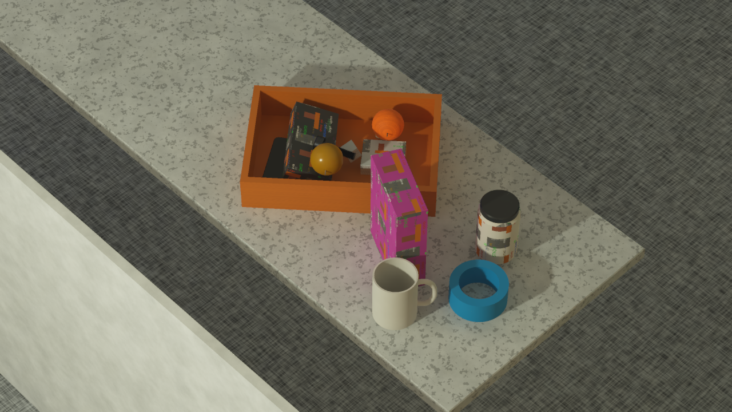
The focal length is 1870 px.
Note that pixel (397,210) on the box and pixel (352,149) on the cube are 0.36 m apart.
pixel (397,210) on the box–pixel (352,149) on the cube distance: 0.36 m.
